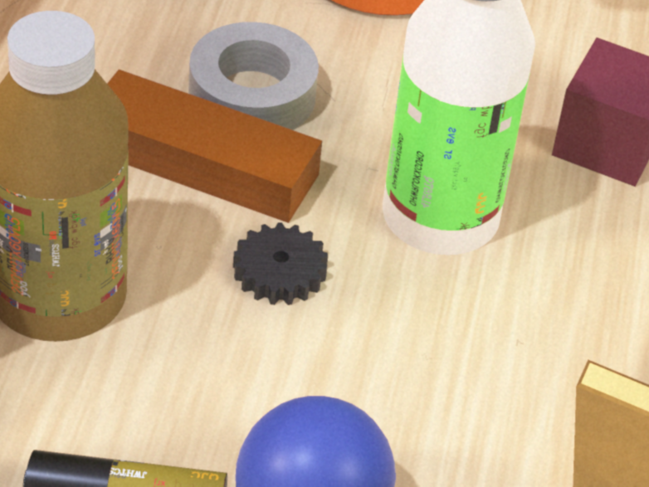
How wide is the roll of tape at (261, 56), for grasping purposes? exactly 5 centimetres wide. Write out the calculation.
Physical span = 5.0 cm (given)
No estimate is needed, so the answer is 5.0 cm.
